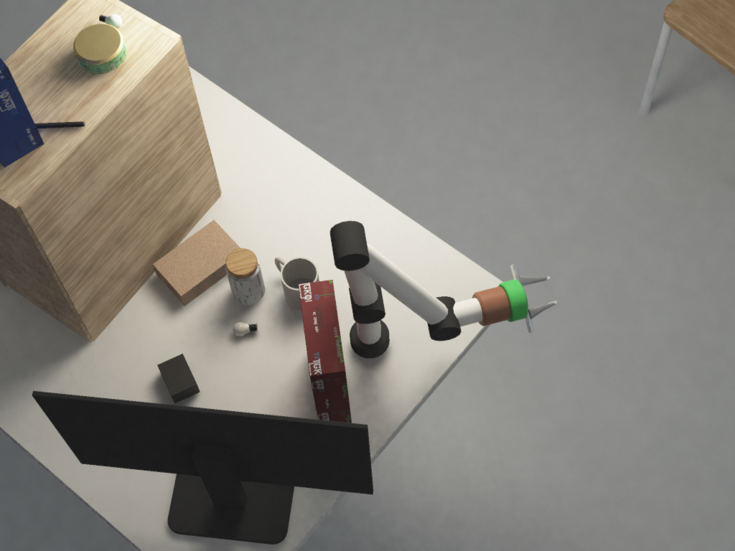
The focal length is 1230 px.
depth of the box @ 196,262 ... 8 feet.
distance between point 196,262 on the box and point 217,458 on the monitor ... 1.8 feet.
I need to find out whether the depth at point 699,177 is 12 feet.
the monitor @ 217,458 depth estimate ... 6.6 feet.
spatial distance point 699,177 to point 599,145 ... 1 foot.
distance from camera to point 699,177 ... 11.9 feet.
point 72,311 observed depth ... 7.5 feet.
